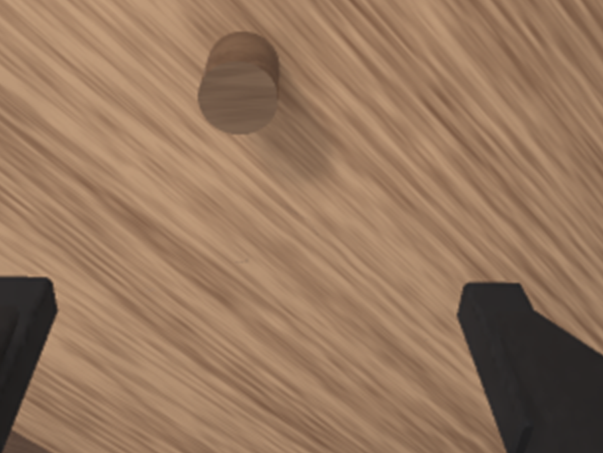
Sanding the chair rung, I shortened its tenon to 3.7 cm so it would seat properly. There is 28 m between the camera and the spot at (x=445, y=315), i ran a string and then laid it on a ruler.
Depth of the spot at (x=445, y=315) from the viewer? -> About 27.7 cm, going by the photo. Is 28 m a typo?
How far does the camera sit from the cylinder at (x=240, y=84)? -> Approximately 18.7 cm.
